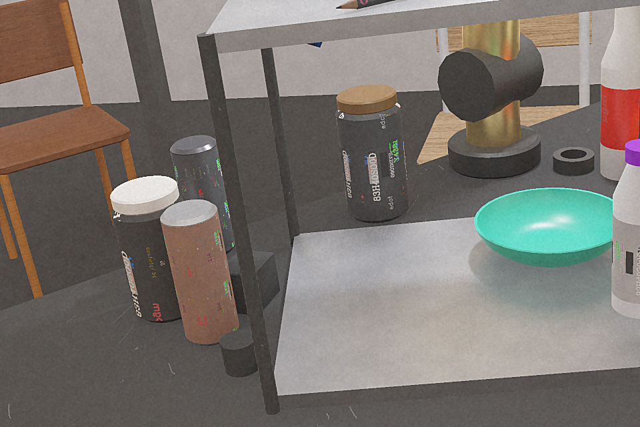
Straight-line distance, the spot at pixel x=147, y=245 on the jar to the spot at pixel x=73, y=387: 14.9 cm.
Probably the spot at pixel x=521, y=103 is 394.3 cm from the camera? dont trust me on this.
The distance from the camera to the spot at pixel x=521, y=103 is 397.6 cm.
